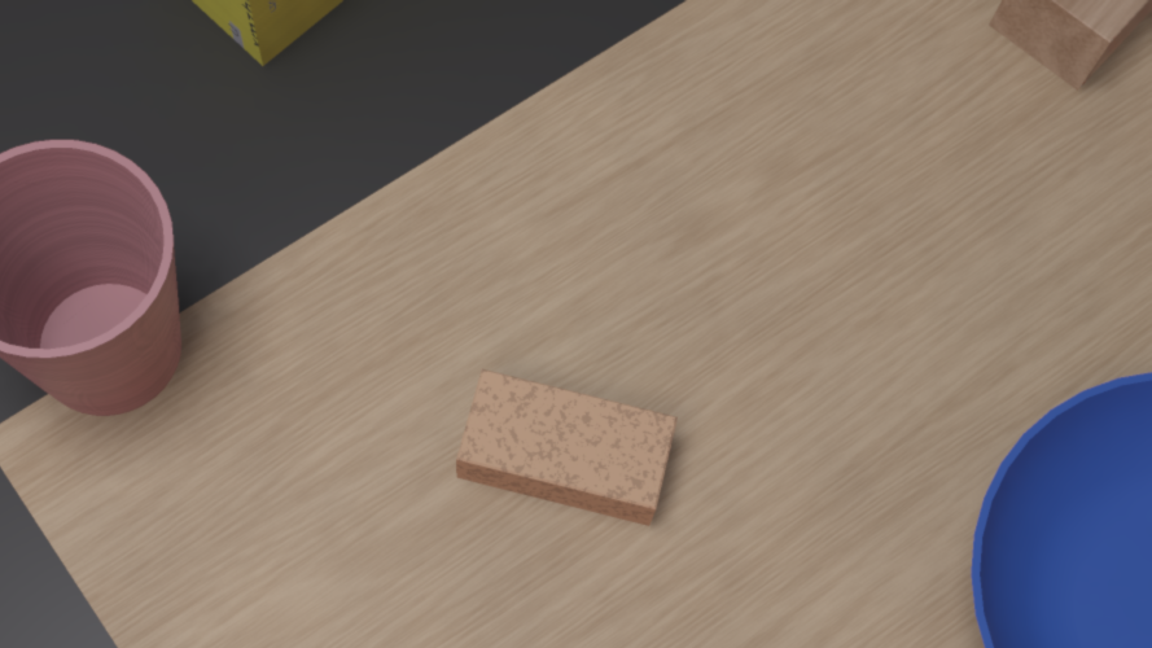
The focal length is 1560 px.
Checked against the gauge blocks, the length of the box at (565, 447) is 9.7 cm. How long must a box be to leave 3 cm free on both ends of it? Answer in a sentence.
Going by the figure you gave, it's 15.7 cm.
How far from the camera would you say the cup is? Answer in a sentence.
The depth at the cup is 77.4 cm.
